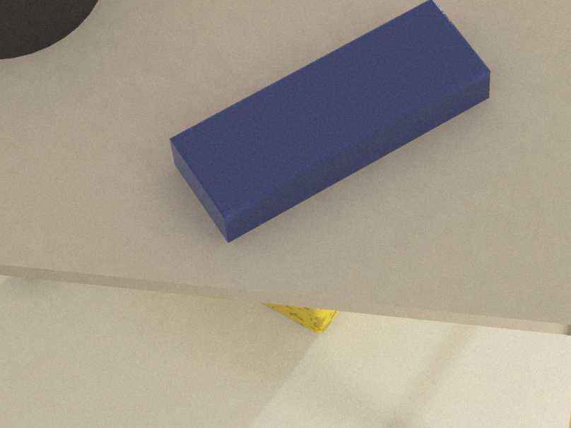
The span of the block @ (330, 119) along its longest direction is 108 mm.
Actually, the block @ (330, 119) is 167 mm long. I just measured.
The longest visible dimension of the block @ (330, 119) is 167 mm.
